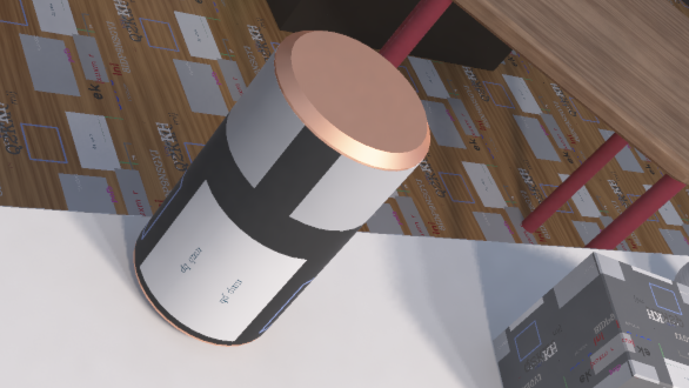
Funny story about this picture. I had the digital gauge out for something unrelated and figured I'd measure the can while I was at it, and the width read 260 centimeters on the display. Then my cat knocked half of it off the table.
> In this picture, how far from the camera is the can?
42 centimeters
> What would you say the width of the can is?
About 6 centimeters, going by the photo. Is 260 centimeters a typo?
